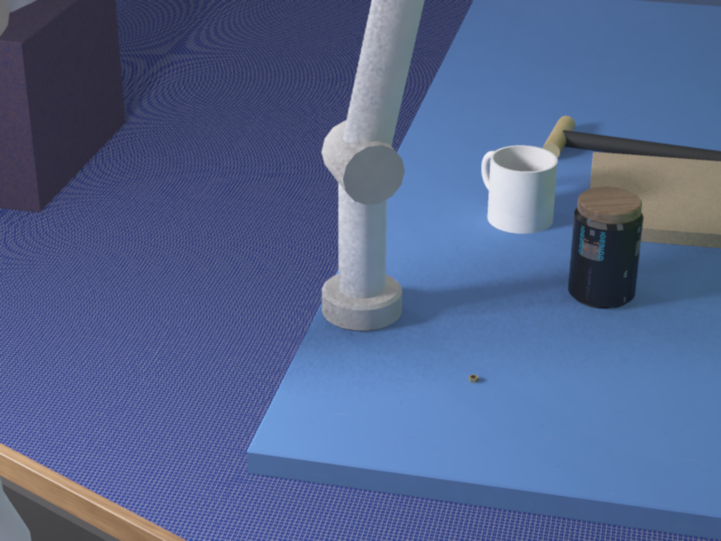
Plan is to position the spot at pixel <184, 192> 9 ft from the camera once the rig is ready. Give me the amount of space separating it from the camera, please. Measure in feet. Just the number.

12.1

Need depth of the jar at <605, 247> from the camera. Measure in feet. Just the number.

5.5

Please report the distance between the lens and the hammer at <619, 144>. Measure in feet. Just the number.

6.9

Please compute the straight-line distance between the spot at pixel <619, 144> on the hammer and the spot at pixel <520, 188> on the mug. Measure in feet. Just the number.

1

